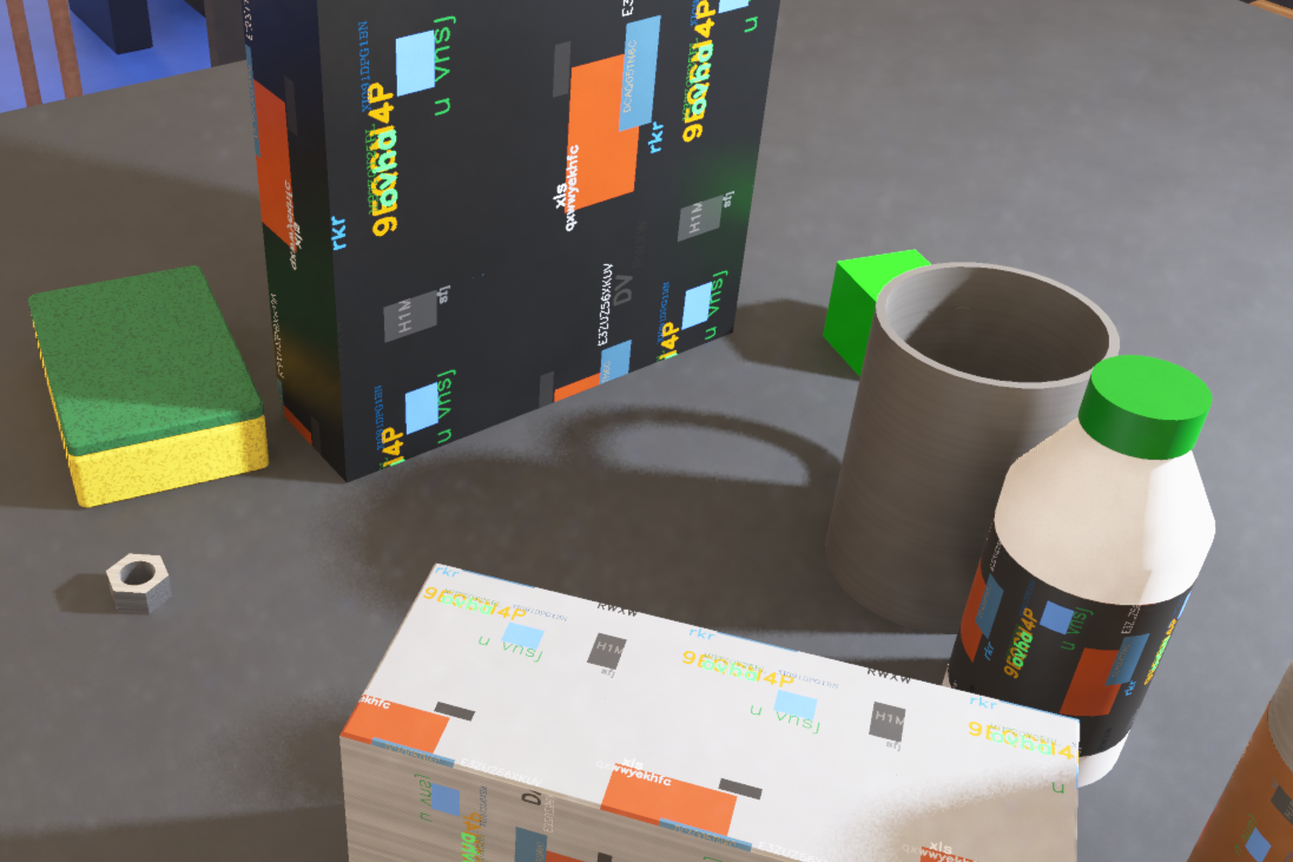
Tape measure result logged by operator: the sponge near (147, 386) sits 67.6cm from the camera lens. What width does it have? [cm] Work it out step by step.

Distance = 67.6 cm (as stated)
Endpoints: (52, 403), (242, 360)
Span in pixels = sqrt((242 - 52)^2 + (403 - 360)^2) = 195 px
Focal length: about 1420 px
Physical span = distance * span in pixels / focal length = 67.6 * 195 / 1420 = 9.3 cm
